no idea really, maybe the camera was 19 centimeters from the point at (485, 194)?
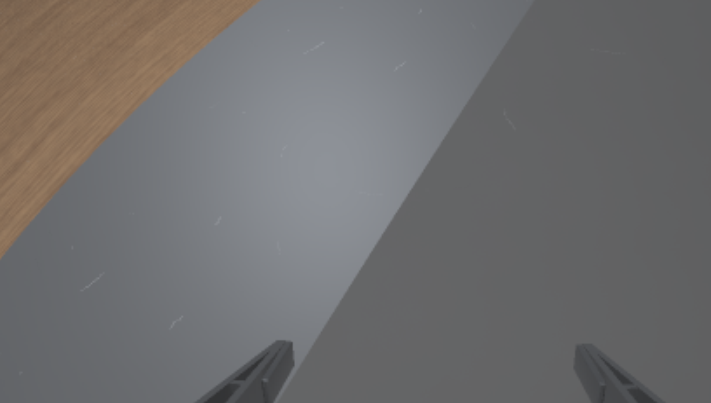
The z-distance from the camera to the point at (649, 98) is 23 centimeters.
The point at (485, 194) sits 21 centimeters from the camera.
